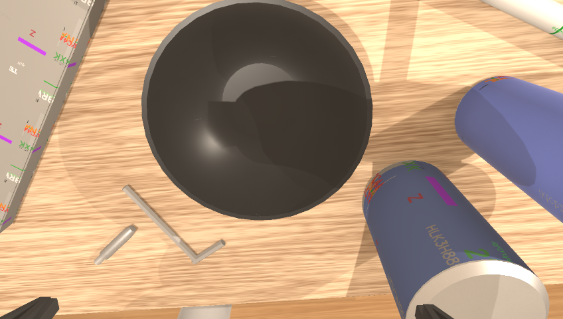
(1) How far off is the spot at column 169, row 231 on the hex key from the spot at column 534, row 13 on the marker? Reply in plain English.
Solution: They're about 28.5 centimetres apart.
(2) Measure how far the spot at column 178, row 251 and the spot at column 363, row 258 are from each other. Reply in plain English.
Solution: Close to 15.1 centimetres.
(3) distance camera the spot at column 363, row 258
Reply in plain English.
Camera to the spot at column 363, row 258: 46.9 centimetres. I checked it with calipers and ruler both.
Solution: It's 46.9 centimetres away.
